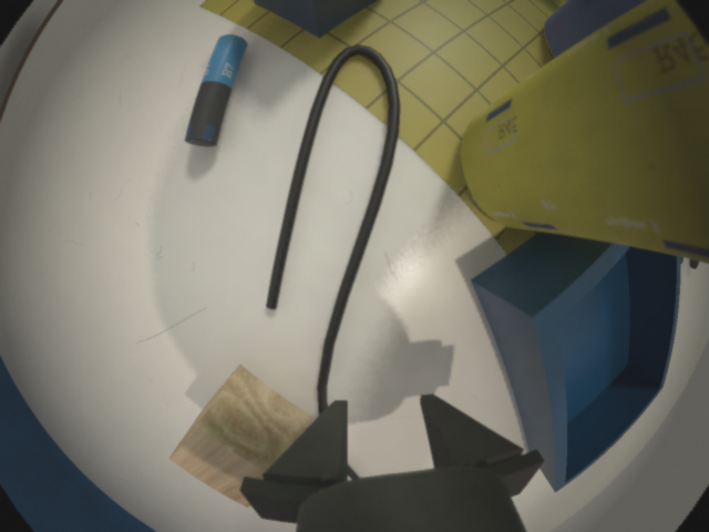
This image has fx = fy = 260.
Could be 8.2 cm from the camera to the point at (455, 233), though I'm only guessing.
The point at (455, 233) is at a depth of 9.8 cm.
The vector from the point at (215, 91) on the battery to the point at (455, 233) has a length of 11.2 cm.
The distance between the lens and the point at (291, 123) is 9 cm.
